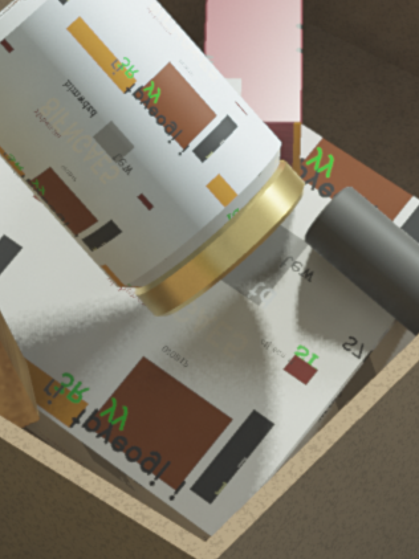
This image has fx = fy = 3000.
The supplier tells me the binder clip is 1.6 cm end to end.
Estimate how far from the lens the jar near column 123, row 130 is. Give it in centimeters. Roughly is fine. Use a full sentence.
Along the camera's viewing axis, the jar near column 123, row 130 is 110 cm out.

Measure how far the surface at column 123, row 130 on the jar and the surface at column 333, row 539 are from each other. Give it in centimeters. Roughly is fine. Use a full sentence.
Measured in 3D, the distance from the surface at column 123, row 130 on the jar to the surface at column 333, row 539 is 17 cm.

